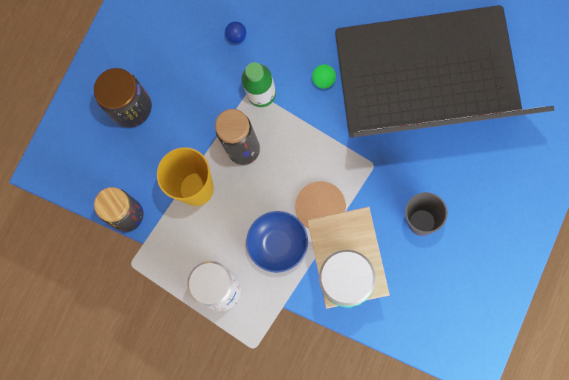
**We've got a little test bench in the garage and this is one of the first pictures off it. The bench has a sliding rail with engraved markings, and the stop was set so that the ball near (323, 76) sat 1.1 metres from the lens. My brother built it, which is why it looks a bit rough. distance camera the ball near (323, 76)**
1.1 metres

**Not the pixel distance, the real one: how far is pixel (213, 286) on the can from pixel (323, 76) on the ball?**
0.34 metres

